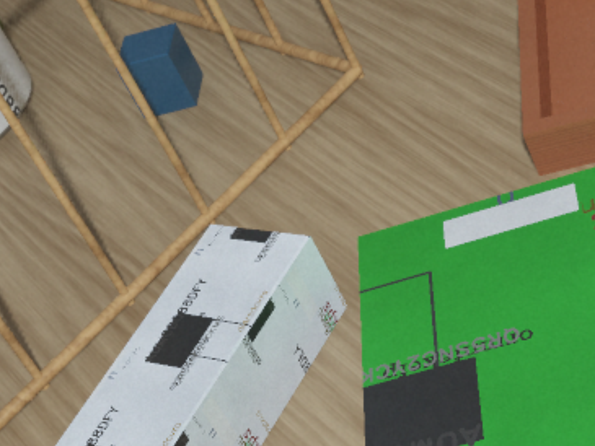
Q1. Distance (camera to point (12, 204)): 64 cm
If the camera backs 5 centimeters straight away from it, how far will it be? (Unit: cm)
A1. 69 centimeters

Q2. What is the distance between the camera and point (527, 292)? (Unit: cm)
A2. 49.4 centimeters

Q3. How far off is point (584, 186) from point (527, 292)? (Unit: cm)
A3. 4.3 centimeters

